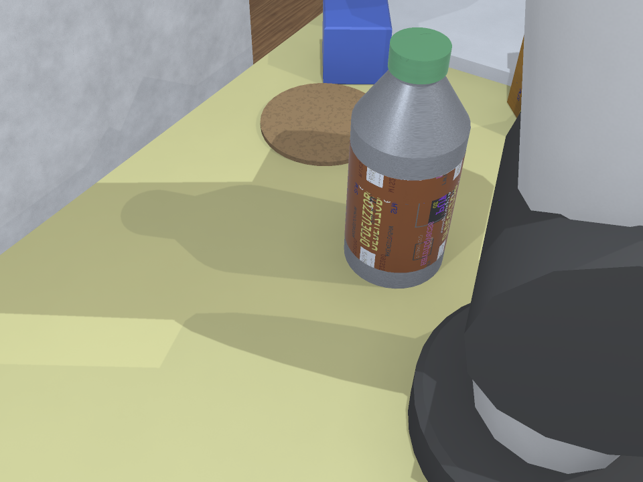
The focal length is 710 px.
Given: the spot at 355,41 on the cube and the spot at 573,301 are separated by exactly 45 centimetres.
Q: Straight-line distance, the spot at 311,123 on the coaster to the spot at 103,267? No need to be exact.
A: Roughly 23 centimetres
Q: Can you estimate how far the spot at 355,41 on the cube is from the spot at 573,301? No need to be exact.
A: 45 centimetres
